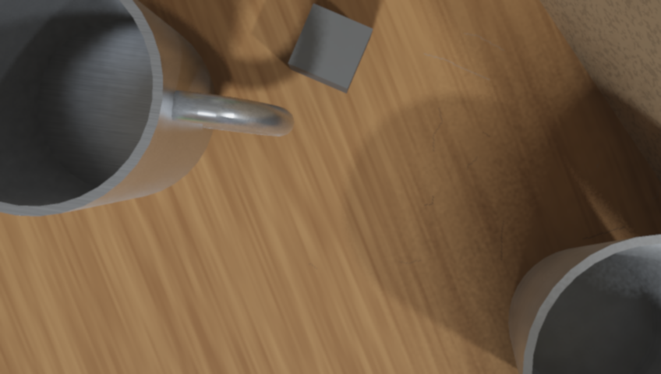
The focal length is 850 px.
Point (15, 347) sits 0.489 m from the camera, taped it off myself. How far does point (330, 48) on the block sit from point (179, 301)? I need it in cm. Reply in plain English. 16.9 centimeters
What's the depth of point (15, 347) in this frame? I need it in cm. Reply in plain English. The camera is 48.9 centimeters from point (15, 347).
